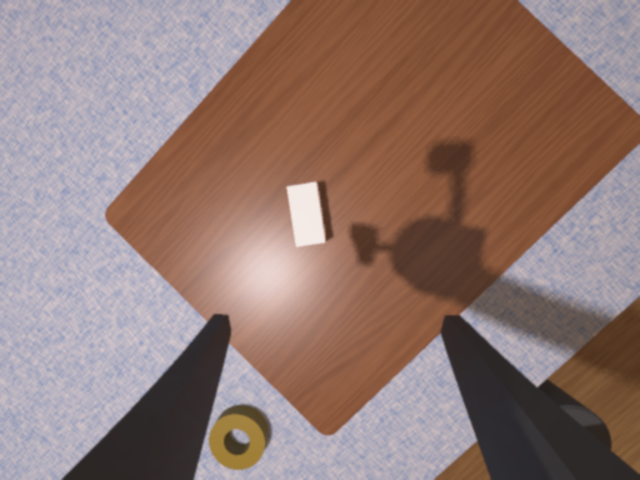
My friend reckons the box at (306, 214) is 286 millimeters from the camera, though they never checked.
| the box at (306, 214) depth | 319 millimeters |
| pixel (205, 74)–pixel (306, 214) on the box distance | 214 millimeters |
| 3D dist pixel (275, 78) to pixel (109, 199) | 256 millimeters |
